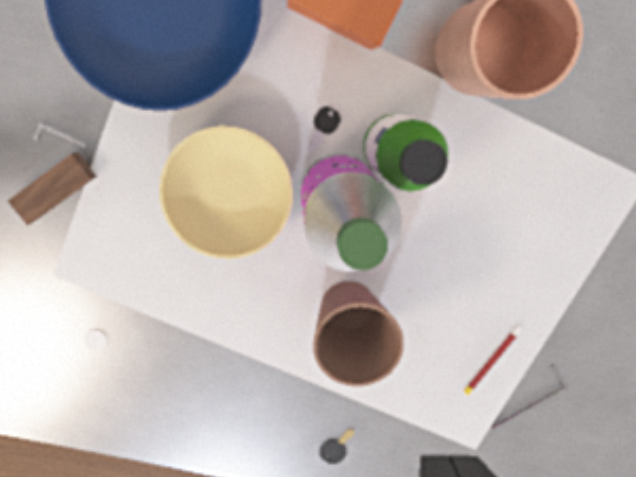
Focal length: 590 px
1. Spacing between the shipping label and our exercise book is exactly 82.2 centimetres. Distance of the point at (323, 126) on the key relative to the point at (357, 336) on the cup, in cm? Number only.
19.3
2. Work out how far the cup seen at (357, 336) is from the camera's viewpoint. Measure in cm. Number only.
54.9
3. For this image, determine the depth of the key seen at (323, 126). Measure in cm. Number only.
51.4
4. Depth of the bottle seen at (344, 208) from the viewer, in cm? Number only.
37.7
